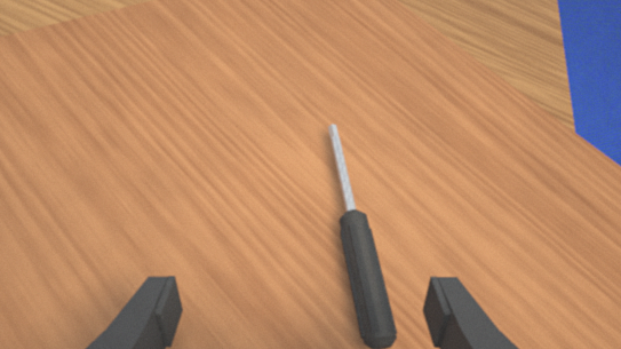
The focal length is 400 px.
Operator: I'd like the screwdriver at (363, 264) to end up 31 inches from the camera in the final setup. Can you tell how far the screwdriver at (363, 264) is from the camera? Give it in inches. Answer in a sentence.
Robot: The screwdriver at (363, 264) has a depth from the camera of 7.3 inches.
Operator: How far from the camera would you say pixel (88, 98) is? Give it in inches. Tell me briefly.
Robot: The depth of pixel (88, 98) is 8.6 inches.
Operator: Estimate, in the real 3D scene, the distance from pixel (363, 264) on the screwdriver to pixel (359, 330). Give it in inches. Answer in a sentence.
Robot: Measured point to point, pixel (363, 264) on the screwdriver and pixel (359, 330) are 1.1 inches apart.
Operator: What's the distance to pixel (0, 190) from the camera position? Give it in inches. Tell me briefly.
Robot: Pixel (0, 190) sits 6.9 inches from the camera.
